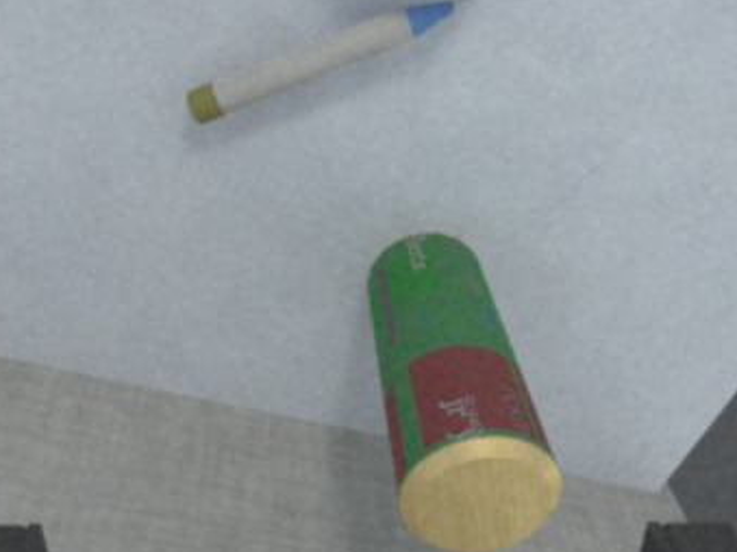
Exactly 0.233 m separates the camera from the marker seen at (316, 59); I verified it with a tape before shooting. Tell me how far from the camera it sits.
0.233 m.
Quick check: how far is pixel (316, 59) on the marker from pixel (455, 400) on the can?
0.11 m.
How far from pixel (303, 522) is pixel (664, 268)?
0.168 m.
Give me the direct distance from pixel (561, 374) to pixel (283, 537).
0.134 m.
